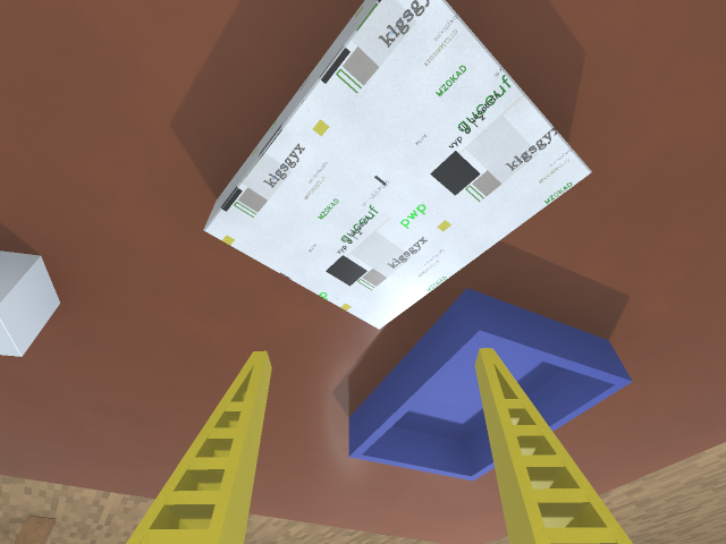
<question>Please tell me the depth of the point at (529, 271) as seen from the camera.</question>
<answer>Roughly 259 mm.</answer>
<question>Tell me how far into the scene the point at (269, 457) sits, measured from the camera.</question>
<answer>I'd estimate 423 mm.</answer>
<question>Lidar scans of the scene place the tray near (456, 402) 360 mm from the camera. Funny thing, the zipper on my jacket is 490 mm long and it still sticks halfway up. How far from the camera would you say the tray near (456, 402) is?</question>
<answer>That's 360 mm.</answer>
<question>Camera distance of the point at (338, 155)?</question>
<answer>Depth: 176 mm.</answer>
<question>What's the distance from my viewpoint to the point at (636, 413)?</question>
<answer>The camera is 386 mm from the point at (636, 413).</answer>
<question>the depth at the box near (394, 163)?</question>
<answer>179 mm from the camera.</answer>
